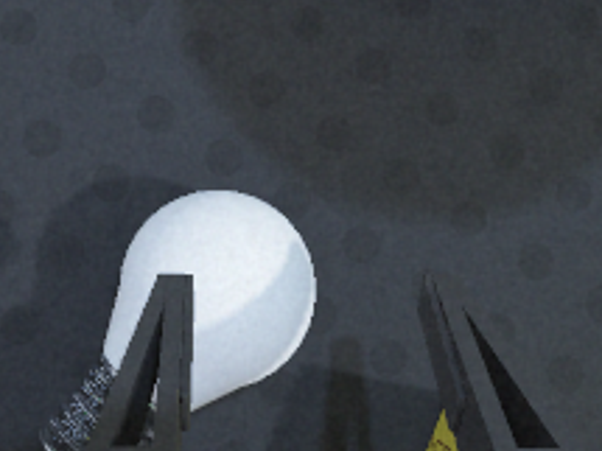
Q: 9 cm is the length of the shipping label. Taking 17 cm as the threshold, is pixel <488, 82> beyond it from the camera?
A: nope
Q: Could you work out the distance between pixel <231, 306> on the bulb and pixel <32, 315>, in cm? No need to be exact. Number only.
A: 4
